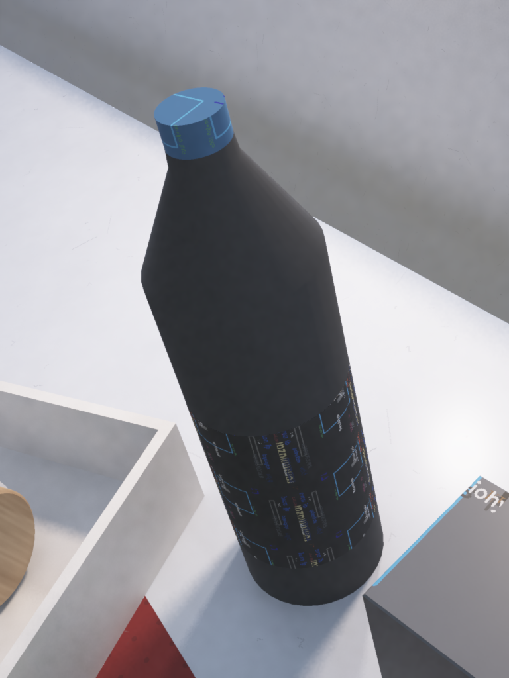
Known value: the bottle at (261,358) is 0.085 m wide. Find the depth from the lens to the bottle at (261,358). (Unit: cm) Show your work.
Physical span ≈ 8.5 cm (your figure)
Opposite edges: (171, 363), (342, 329)
Span in pixels = sqrt((342 - 171)^2 + (363 - 329)^2) = 174 px
Focal length ≈ 930 px
Distance = focal length * physical span / span in pixels = 930 * 8.5 / 174 = 45.4 cm
